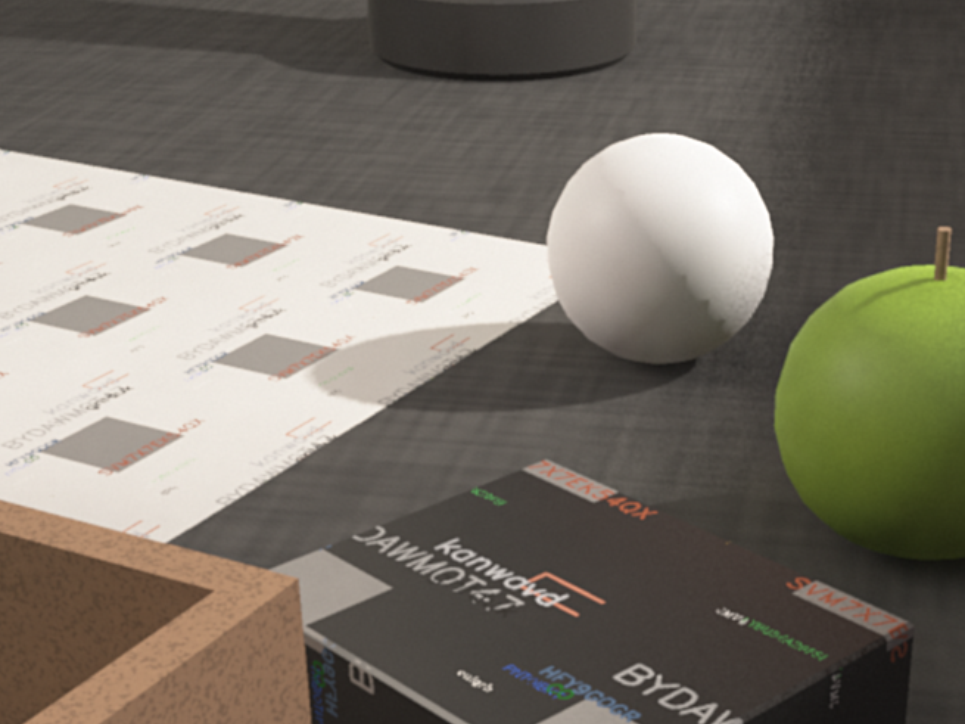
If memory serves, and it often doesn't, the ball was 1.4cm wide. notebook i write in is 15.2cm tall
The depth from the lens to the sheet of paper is 50.4cm.
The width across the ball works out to 5.4cm.
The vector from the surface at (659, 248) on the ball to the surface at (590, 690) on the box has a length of 18.1cm.
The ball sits 44.3cm from the camera.
